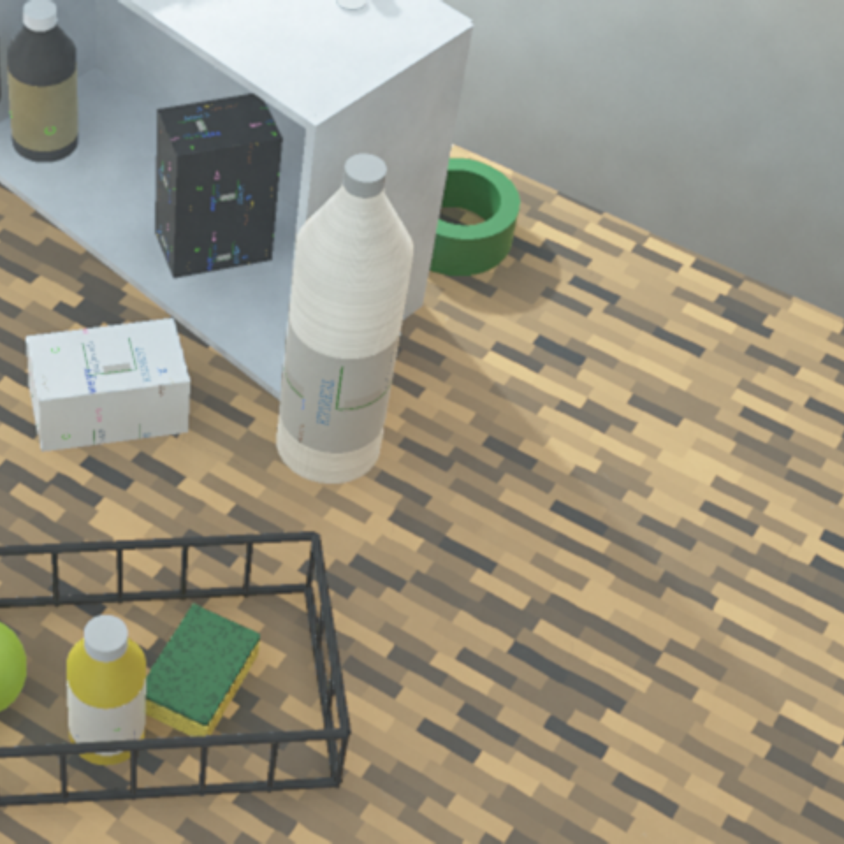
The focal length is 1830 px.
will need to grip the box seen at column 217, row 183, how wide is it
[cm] 11 cm
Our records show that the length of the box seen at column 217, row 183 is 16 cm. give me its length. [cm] 16 cm
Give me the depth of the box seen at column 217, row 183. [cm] 159 cm
